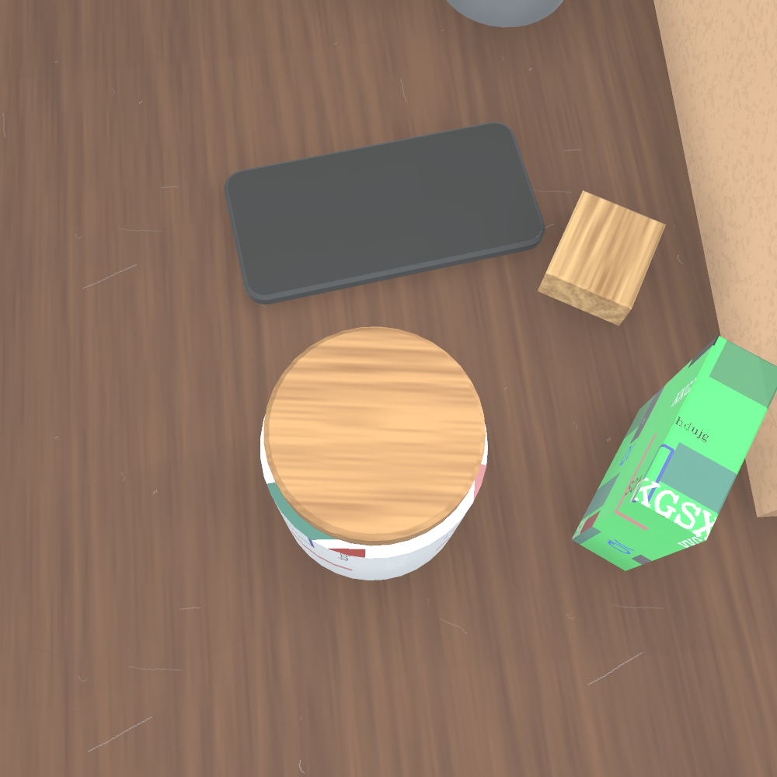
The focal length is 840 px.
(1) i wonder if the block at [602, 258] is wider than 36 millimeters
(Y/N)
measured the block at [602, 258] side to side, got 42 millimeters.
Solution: Y.
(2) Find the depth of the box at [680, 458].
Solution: 291 millimeters.
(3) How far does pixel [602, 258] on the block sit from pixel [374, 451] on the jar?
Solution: 175 millimeters.
